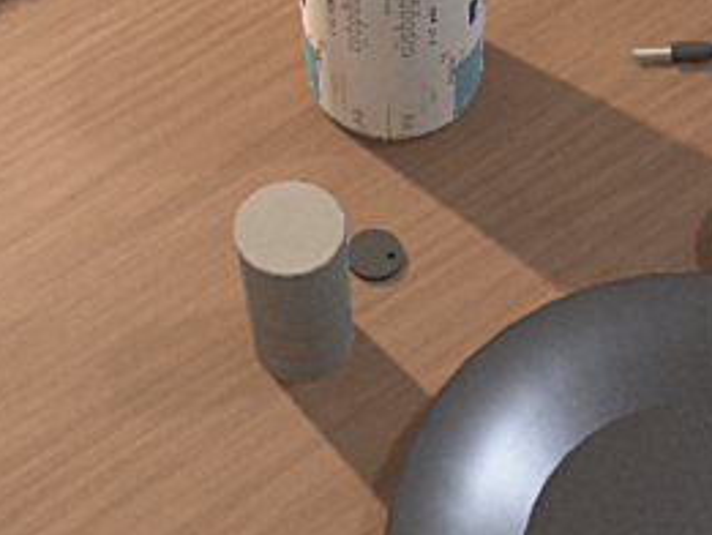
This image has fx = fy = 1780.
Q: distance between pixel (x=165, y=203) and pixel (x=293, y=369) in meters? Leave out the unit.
0.11
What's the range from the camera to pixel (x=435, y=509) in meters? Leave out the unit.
0.69
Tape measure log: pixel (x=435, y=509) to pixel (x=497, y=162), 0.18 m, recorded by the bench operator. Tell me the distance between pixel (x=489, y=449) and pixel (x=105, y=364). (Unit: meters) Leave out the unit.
0.17
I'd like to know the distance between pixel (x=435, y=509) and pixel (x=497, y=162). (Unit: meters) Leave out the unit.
0.18
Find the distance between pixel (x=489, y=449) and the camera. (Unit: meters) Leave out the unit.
0.72
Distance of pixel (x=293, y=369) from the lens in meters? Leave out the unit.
0.74
